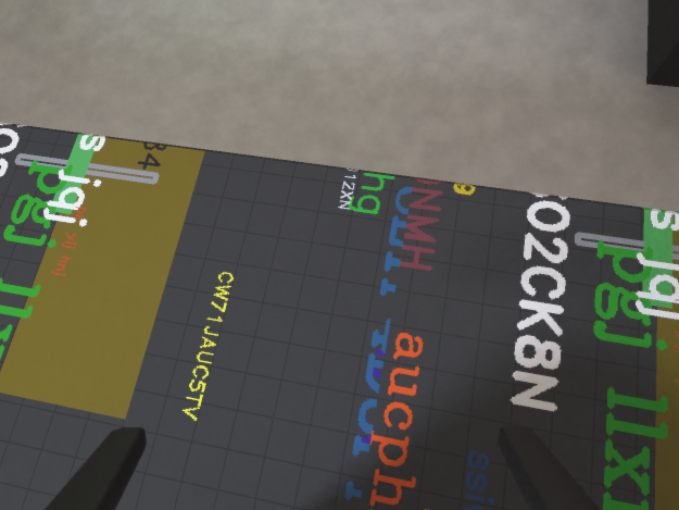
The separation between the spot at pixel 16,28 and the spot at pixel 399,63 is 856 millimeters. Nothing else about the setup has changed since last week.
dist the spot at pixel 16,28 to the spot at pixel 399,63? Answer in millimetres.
Based on your figure, 856 millimeters.
